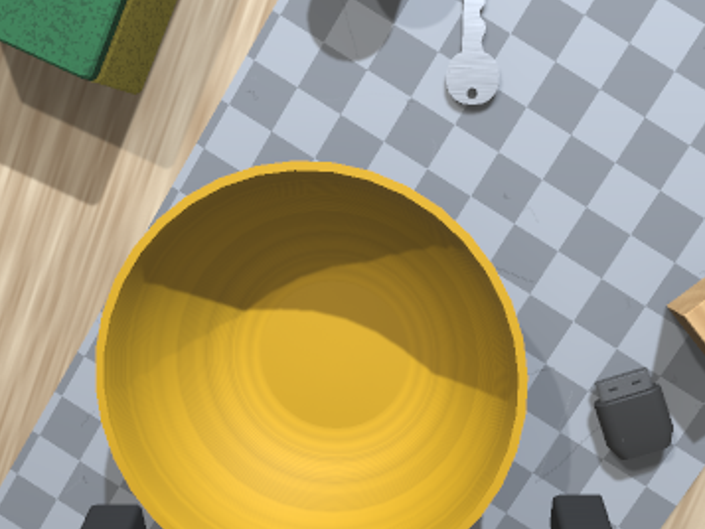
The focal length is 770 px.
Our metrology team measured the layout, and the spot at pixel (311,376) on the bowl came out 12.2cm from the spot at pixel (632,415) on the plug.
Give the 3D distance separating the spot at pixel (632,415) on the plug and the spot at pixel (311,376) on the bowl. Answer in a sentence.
It comes to 12.2cm.
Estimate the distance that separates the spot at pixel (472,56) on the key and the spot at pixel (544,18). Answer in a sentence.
I get 2.9cm.
